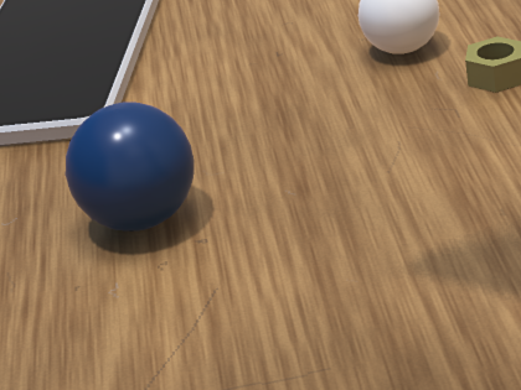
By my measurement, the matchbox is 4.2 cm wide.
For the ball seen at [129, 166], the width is 3.9 cm.
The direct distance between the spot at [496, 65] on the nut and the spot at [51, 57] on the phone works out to 17.4 cm.
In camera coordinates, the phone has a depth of 54.2 cm.
